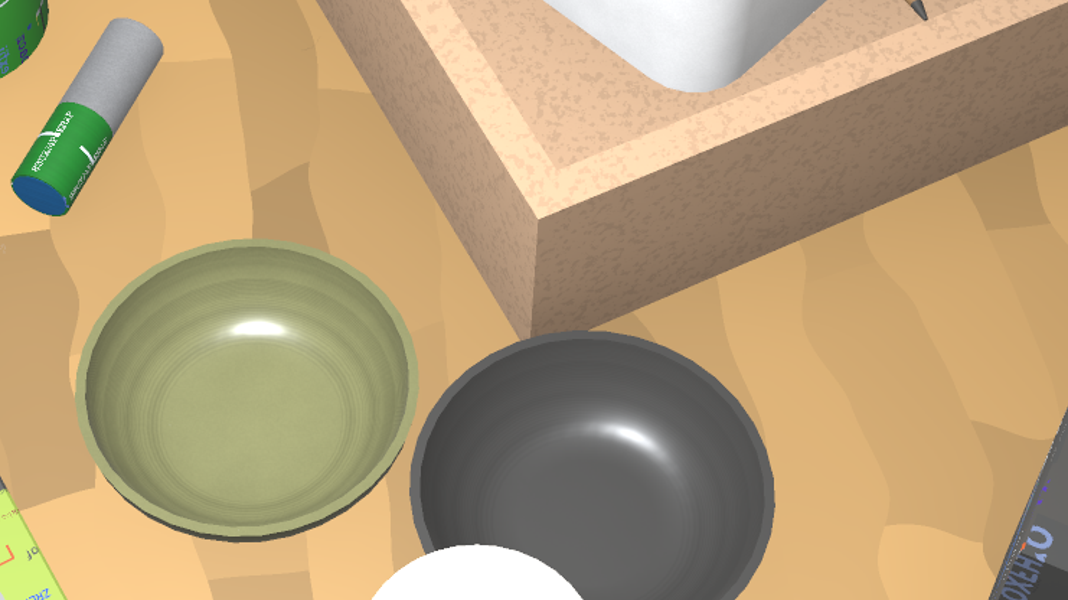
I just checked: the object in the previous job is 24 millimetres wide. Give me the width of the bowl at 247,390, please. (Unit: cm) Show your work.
Distance ≈ 72.1 cm
Edge pixels: (75, 390), (418, 390)
Span in the image = 418 − 75 = 343 px
Focal length ≈ 2440 px
Physical span = distance × span in the image ÷ focal length = 72.1 × 343 ÷ 2440 = 10.1 cm
